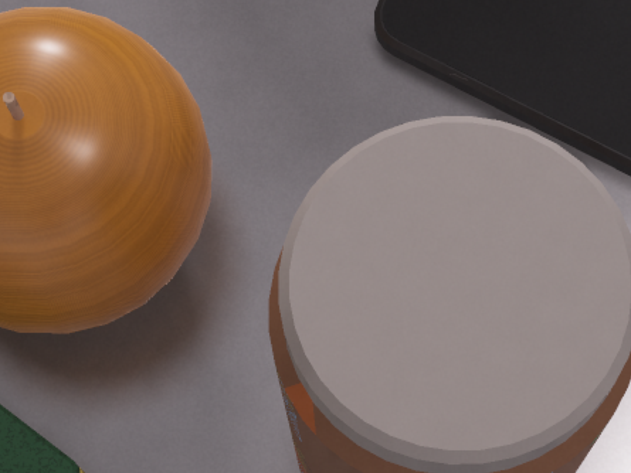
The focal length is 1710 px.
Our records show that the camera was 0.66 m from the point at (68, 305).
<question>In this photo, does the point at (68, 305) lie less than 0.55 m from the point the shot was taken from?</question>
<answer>no</answer>
